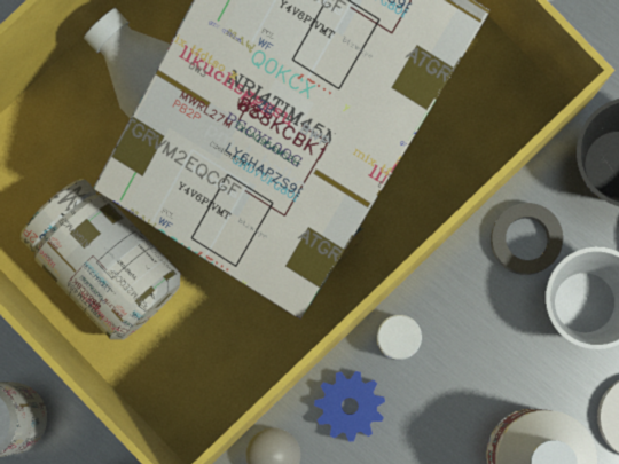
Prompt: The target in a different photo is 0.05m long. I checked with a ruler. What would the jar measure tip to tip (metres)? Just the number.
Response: 0.11

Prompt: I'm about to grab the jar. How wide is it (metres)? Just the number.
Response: 0.07

